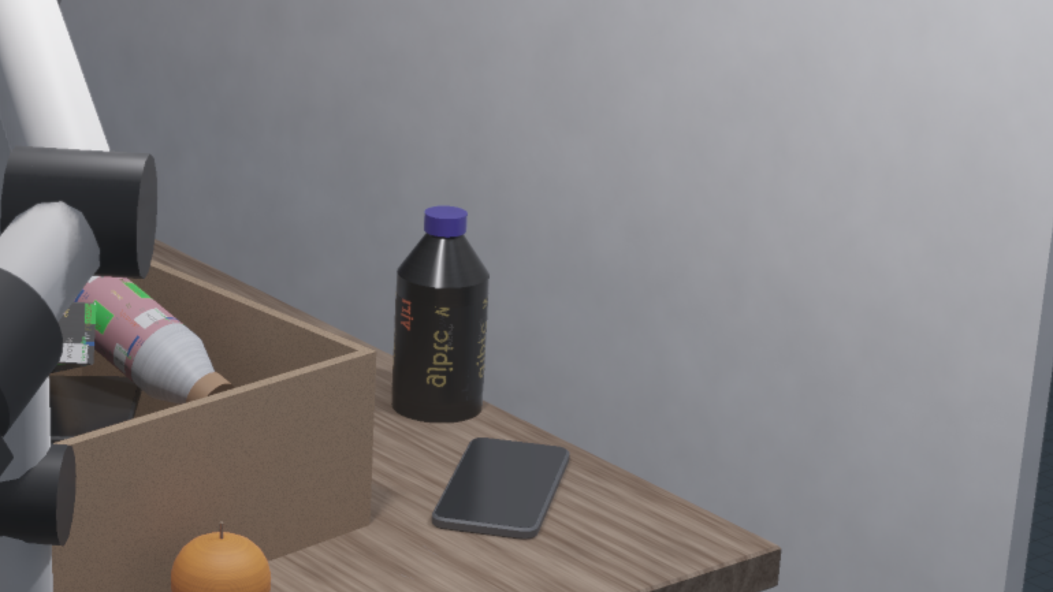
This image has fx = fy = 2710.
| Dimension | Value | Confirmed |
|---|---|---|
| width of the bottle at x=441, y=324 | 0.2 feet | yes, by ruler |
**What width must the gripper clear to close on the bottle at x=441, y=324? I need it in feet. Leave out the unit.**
0.2

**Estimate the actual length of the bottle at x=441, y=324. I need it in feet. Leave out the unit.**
0.5

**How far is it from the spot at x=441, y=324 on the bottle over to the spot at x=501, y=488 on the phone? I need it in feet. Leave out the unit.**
0.5

